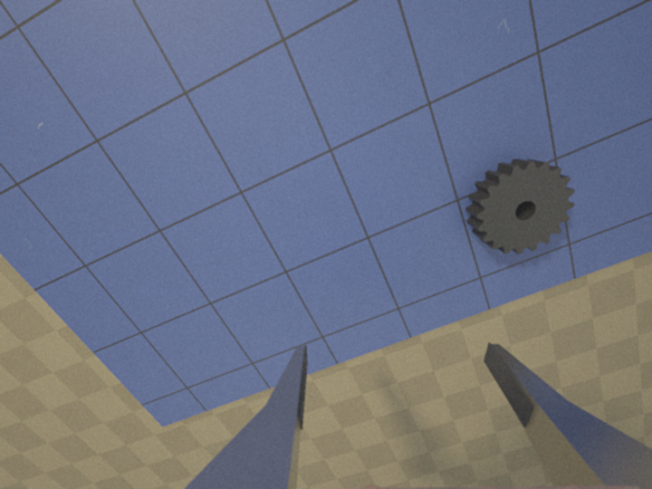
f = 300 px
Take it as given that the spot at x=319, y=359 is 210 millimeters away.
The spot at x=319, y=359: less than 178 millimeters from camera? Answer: no
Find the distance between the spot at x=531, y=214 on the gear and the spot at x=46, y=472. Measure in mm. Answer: 410
